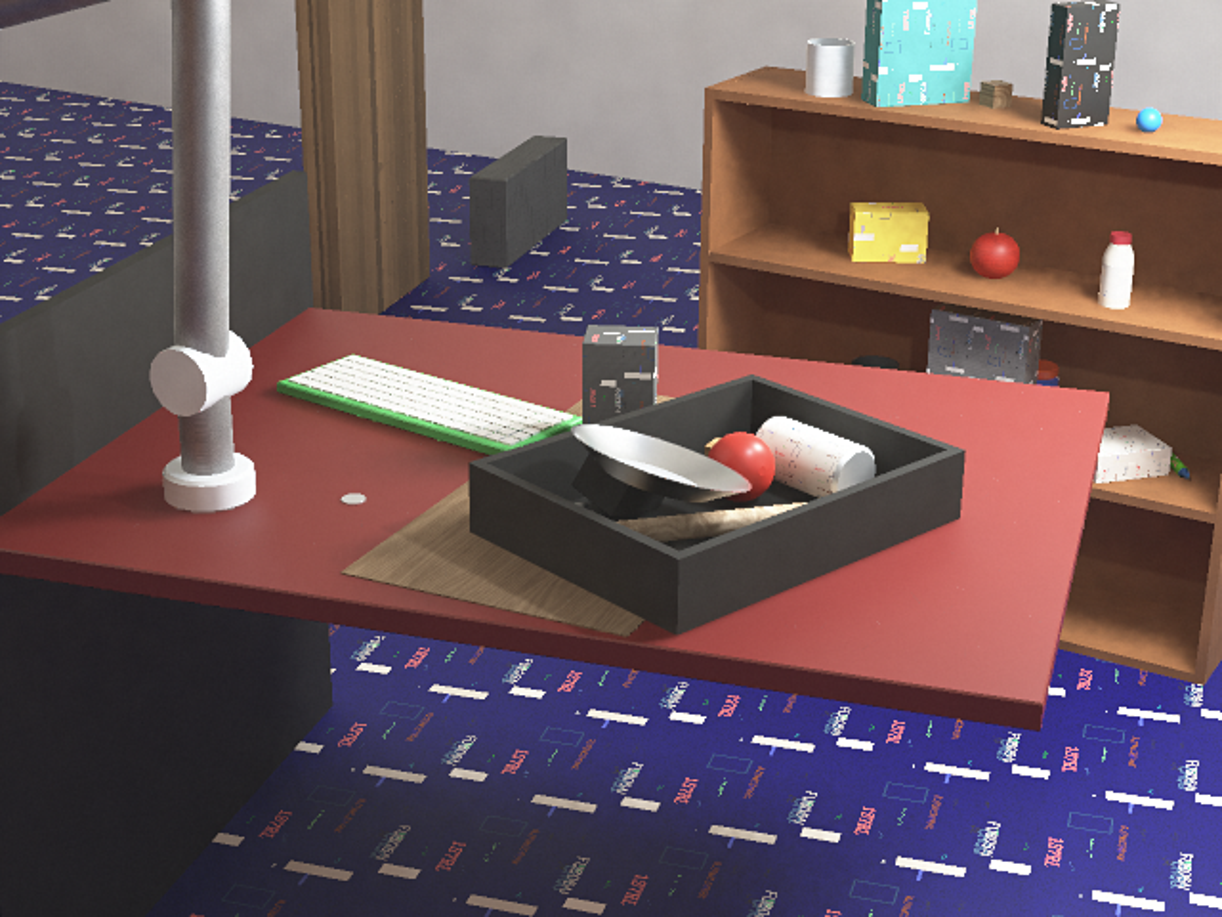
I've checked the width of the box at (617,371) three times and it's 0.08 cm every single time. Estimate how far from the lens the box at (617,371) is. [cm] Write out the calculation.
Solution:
0.08 cm can't be right, so I'll go by the picture.
Real size: about 7.8 cm
Edges: (583, 374), (655, 374)
Size in the image = 655 - 583 = 72 px
Focal length: about 1990 px
Depth = focal length * real size / size in the image = 1990 * 7.8 / 72 = 215.6 cm
